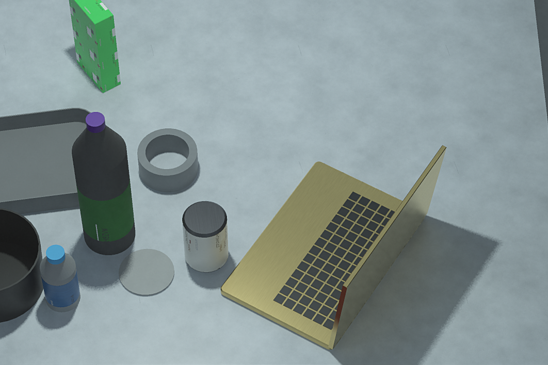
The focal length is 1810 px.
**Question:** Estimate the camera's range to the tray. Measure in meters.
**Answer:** 3.18m.

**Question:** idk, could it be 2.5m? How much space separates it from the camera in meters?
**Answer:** 3.18m.

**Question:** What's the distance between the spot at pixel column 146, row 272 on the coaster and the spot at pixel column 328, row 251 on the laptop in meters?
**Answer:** 0.31m.

